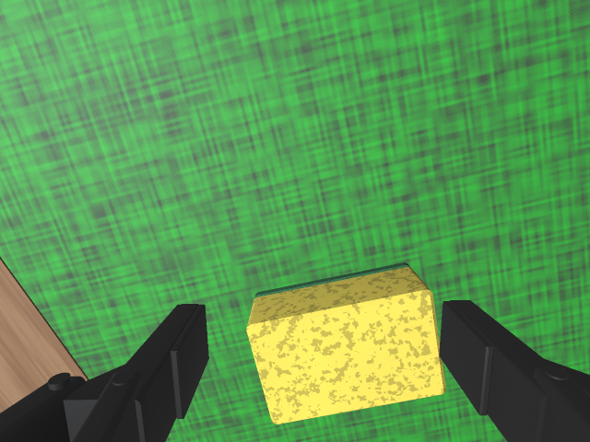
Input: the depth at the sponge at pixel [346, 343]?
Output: 173 millimetres.
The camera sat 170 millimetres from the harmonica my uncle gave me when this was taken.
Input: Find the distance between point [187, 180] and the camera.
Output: 195 millimetres.
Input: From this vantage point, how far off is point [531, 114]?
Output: 186 millimetres.
